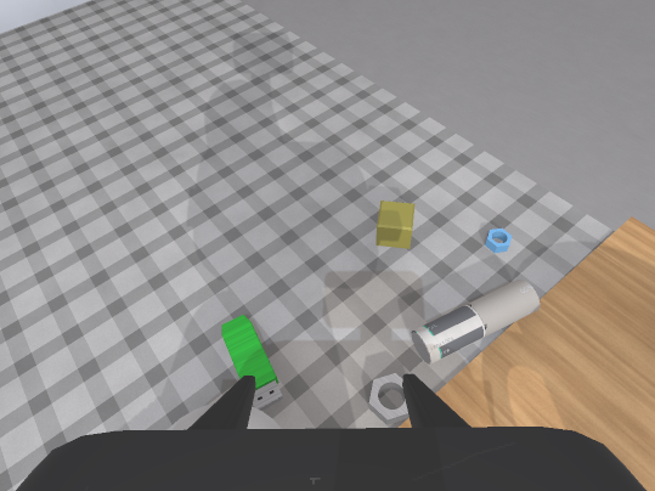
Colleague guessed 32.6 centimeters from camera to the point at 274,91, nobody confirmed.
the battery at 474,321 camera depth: 20.6 centimeters
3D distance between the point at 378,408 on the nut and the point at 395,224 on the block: 10.2 centimeters
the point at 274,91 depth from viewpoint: 36.4 centimeters
